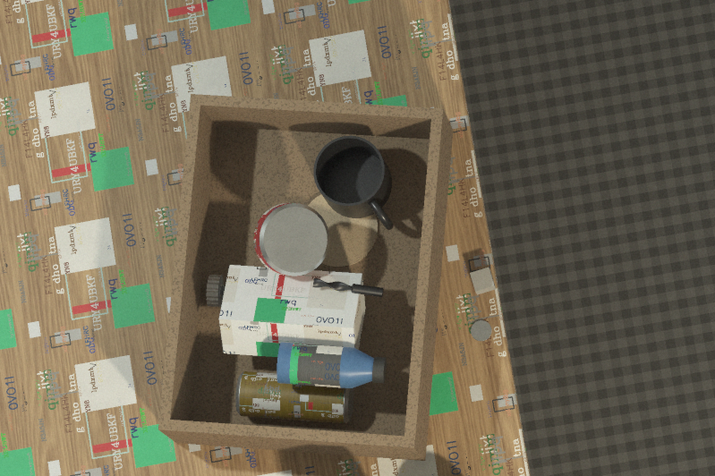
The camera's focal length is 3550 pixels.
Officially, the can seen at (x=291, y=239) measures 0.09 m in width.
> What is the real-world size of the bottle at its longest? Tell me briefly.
It's 0.13 m long.
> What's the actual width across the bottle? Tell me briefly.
0.05 m wide.
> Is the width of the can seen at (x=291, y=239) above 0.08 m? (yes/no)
yes
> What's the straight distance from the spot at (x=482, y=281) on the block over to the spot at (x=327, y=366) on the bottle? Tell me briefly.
0.23 m
